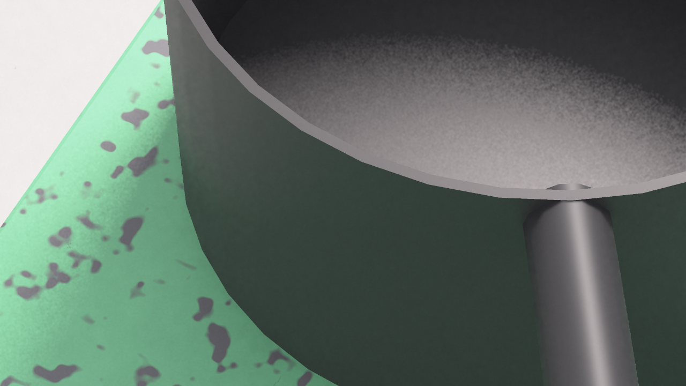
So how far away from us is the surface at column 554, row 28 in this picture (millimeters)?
852 millimeters.

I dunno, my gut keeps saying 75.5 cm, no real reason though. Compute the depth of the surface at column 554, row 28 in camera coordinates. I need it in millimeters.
852 millimeters.

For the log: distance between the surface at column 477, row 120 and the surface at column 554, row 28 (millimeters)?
43 millimeters.

